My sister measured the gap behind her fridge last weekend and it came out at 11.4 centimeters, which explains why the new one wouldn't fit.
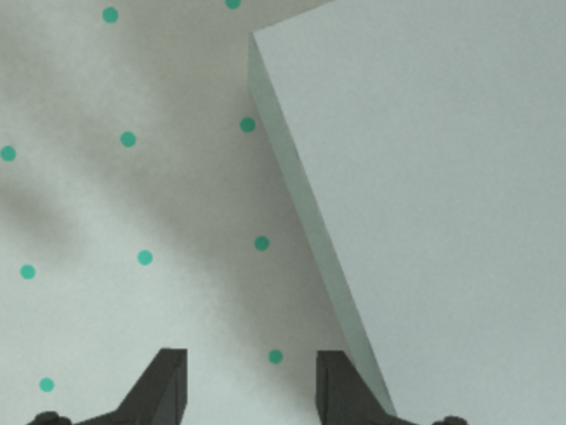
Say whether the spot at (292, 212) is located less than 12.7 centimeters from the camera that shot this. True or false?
false

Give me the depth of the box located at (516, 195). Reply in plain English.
The box located at (516, 195) sits about 13.8 centimeters away.

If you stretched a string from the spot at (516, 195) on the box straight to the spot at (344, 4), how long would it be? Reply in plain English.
Close to 6.7 centimeters.

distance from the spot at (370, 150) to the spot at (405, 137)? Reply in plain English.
1 centimeter

